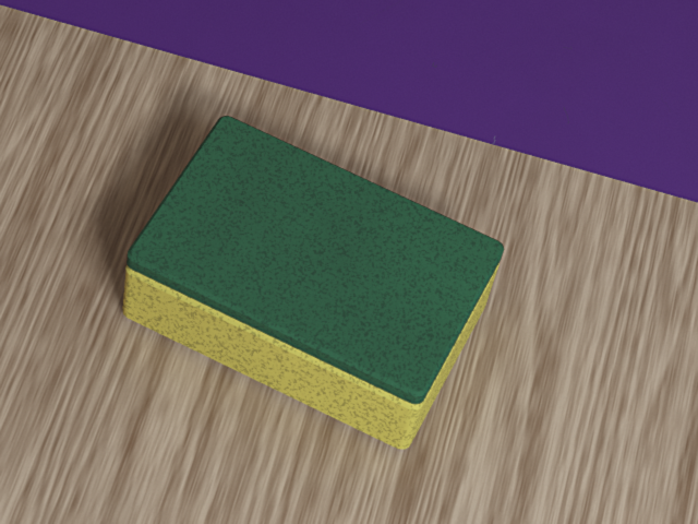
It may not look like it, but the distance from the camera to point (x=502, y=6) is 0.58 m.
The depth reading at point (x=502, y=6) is 0.58 m.
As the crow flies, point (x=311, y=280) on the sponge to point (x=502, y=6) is 0.128 m.
